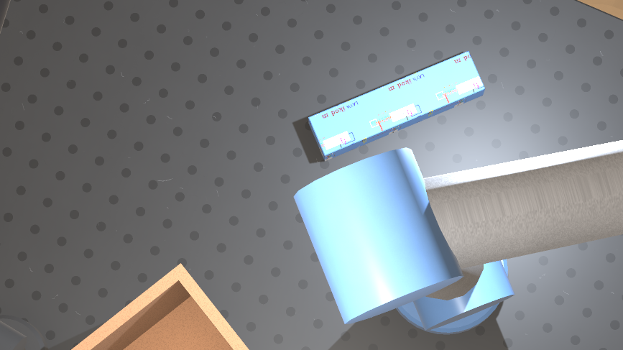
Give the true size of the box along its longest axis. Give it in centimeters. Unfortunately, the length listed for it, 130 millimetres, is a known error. approximately 18 cm
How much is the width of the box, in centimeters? approximately 5 cm
